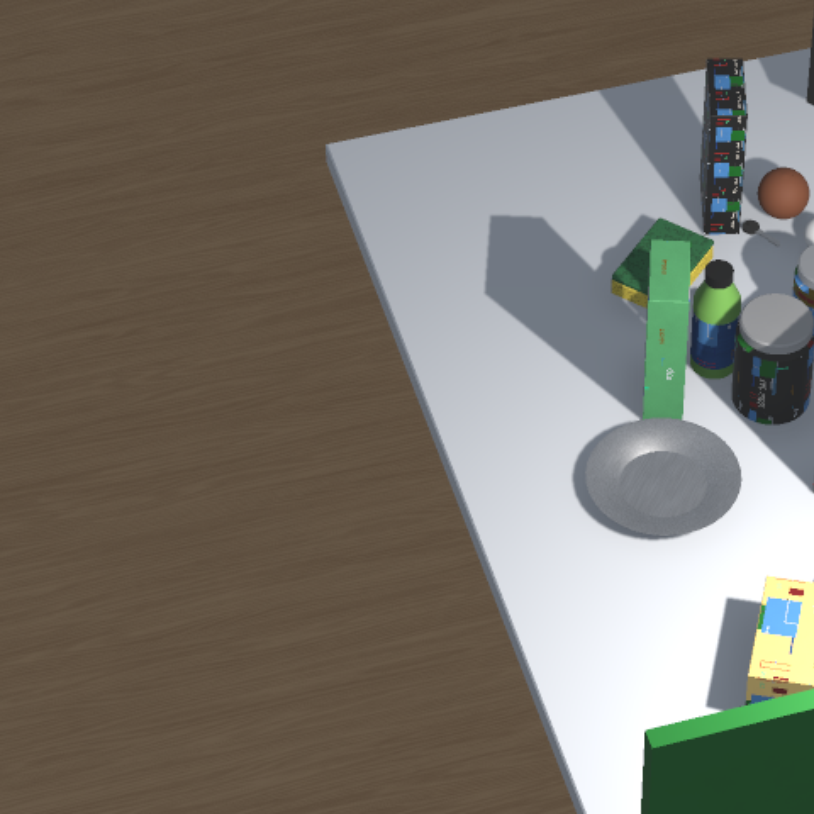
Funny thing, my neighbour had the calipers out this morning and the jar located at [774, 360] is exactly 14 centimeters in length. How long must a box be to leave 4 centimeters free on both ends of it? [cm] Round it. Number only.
22

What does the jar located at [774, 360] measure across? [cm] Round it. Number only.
8

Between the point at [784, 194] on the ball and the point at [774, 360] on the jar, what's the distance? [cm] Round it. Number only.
31

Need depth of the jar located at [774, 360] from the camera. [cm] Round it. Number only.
384

